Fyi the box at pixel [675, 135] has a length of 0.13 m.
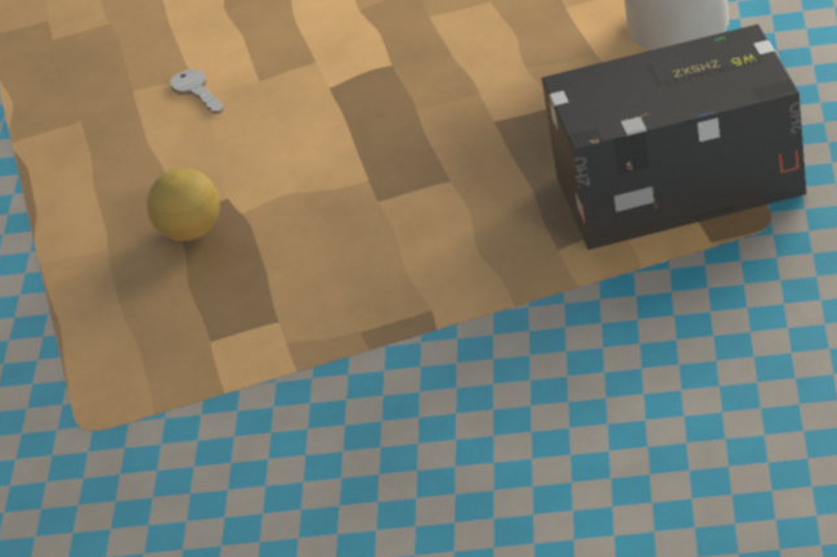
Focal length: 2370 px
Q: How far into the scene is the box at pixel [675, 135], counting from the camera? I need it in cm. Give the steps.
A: Physical span ~ 13.0 cm (your figure)
Edges: (555, 166), (800, 104)
Span in the image = sqrt((800 - 555)**2 + (166 - 104)**2) = 253 px
Depth = focal length * physical span / span in the image = 2370 * 13.0 / 253 = 121.8 cm
